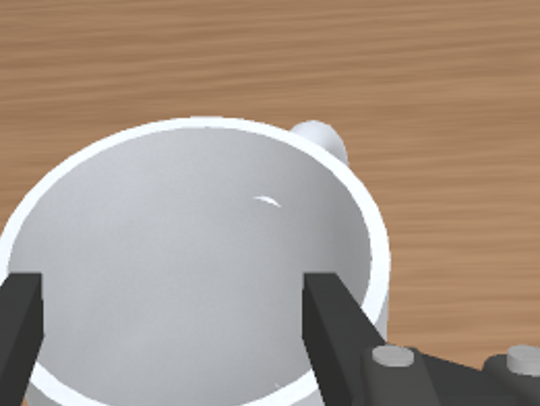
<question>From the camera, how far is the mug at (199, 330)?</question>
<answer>Around 23.5cm</answer>
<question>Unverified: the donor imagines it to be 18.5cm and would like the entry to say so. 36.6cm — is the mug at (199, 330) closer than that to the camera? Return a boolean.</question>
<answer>True</answer>
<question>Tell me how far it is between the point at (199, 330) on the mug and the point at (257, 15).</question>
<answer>Around 20.1cm</answer>
